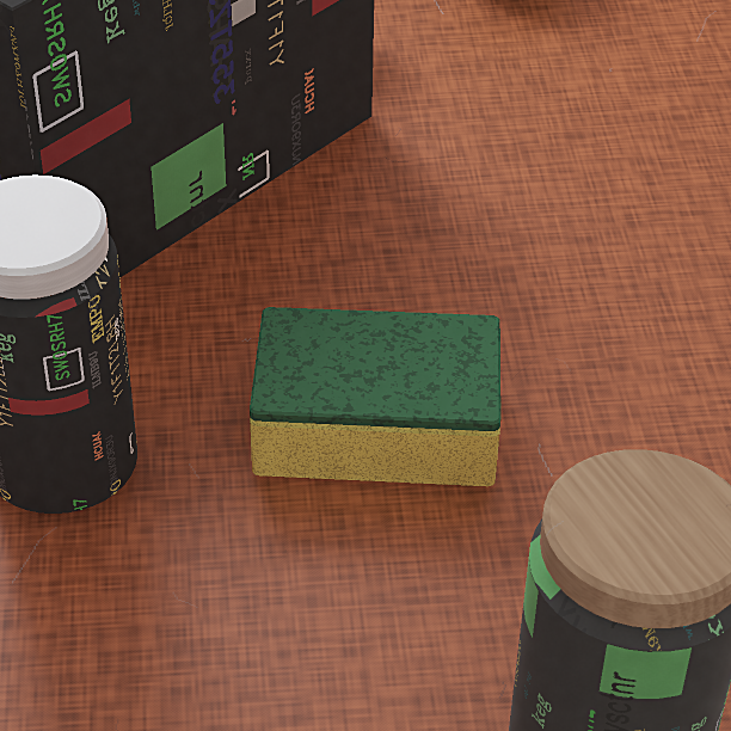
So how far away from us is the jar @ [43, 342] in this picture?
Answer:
Relative to the camera, the jar @ [43, 342] sits at a depth of 69 cm.
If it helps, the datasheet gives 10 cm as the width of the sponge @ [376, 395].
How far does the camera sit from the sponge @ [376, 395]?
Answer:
The camera is separated from the sponge @ [376, 395] by 74 cm.
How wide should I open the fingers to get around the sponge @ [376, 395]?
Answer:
The sponge @ [376, 395] measures 10 cm across.
